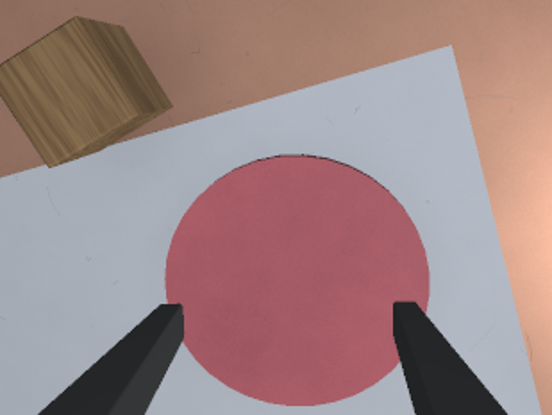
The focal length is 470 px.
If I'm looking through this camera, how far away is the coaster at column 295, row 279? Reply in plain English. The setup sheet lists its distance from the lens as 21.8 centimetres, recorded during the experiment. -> Using the given value, 21.8 centimetres.
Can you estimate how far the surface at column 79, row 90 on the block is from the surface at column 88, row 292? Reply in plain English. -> I get 10.6 centimetres.
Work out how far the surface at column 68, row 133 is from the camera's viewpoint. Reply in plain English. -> The depth is 17.5 centimetres.
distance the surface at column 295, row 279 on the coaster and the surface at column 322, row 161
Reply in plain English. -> Straight line: 5.5 centimetres.
